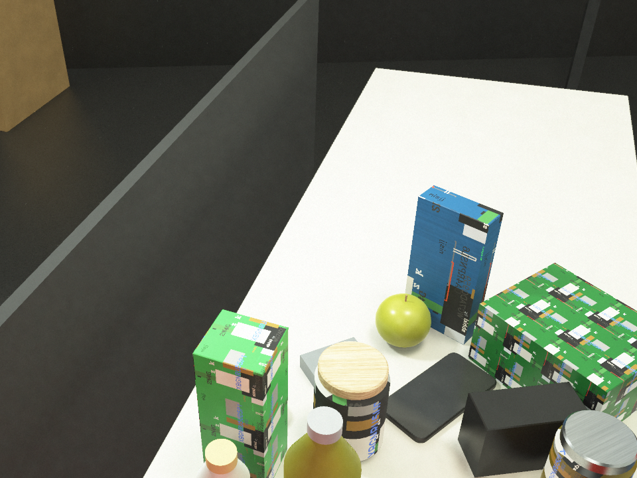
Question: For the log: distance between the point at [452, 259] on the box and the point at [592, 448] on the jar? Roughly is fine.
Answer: 29 cm

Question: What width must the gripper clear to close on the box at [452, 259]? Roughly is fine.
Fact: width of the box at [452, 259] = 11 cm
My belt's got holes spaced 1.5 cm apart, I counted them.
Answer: 11 cm

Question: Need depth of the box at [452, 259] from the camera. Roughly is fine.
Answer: 96 cm

